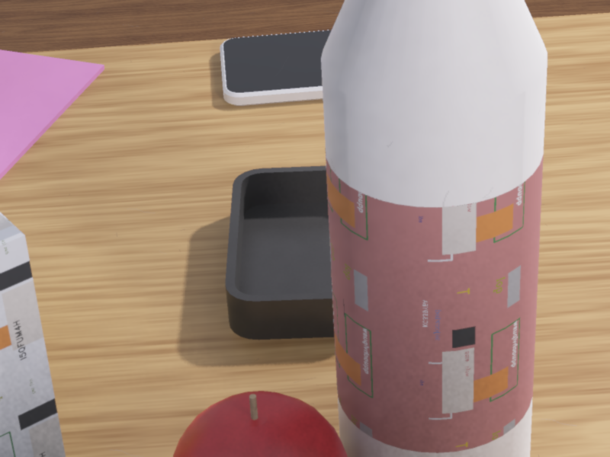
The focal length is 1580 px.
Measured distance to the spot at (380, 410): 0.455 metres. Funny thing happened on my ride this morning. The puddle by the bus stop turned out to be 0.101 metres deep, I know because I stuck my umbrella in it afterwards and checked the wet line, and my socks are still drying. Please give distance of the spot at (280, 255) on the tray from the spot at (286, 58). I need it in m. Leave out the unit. 0.146
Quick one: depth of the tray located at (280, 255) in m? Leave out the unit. 0.591
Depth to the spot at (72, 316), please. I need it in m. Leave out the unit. 0.57
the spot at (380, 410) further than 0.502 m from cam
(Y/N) N.
